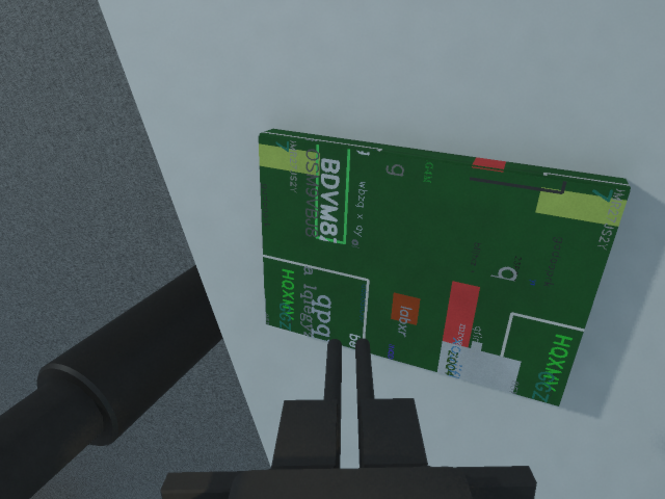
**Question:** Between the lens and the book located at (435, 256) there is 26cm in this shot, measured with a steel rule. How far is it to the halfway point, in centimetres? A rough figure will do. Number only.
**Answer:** 13

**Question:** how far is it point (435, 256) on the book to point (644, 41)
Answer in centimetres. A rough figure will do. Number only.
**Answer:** 14

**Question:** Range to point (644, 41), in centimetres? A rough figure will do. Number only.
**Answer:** 20

